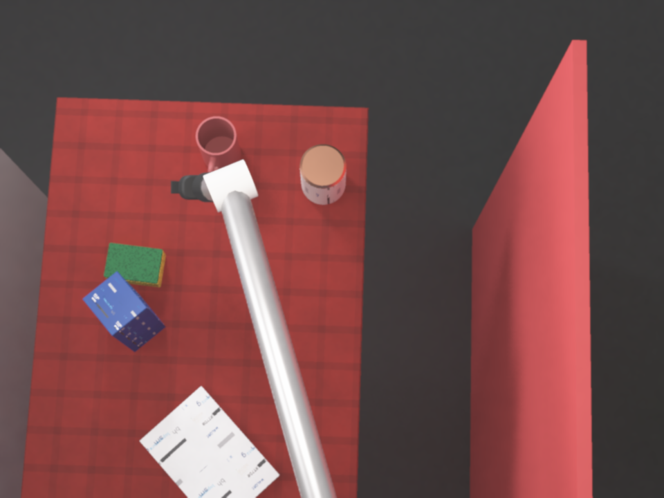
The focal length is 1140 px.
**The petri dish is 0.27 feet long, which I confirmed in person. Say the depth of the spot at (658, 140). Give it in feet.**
9.5 feet.

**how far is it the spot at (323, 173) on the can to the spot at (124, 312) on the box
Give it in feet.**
1.3 feet.

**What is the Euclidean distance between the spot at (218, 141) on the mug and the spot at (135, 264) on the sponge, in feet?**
0.8 feet.

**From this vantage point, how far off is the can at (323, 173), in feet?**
5.9 feet.

